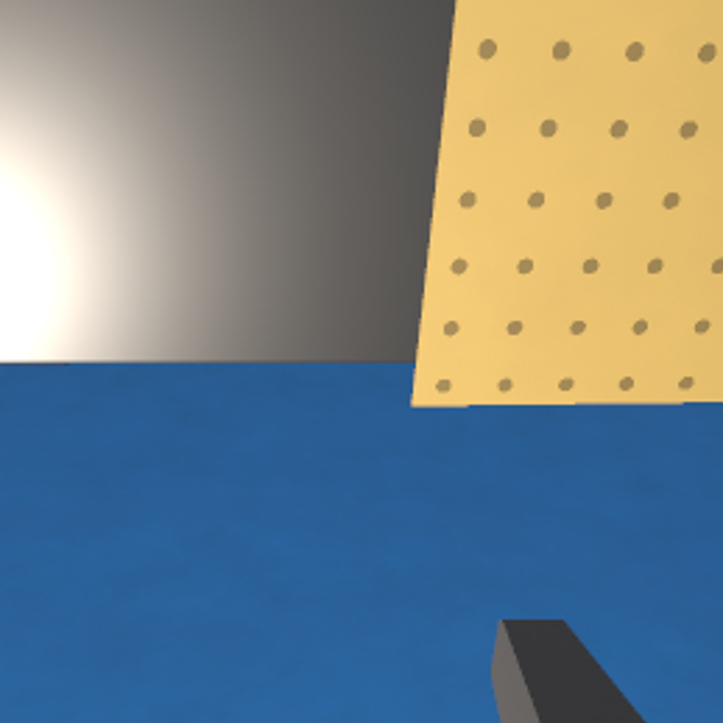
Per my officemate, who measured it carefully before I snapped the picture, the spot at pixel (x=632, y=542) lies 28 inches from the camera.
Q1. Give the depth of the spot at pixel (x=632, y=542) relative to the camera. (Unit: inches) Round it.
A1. 28 inches.

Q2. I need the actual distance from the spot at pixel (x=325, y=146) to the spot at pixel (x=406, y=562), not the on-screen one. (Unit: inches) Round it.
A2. 16 inches.

